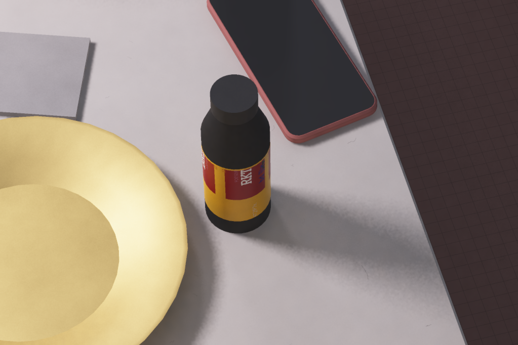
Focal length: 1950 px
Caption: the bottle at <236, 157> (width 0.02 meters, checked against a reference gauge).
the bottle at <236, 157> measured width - 0.02 meters
